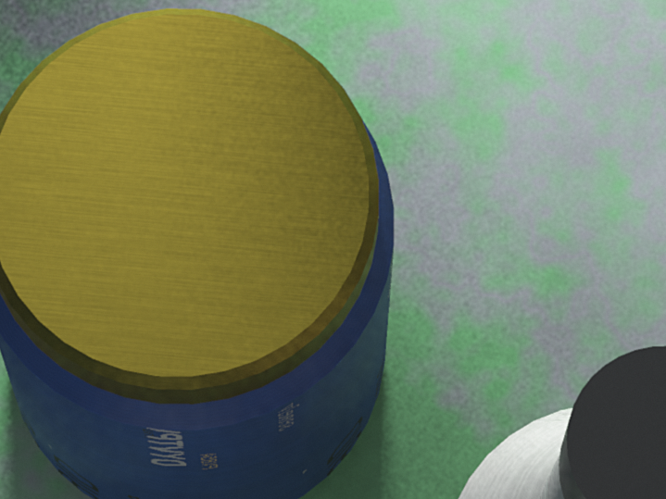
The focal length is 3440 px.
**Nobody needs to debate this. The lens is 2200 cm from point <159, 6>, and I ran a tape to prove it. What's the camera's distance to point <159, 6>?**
That 2200 cm doesn't fit this picture. I'd estimate 77.9 cm.

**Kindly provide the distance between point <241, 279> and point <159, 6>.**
approximately 15.1 cm

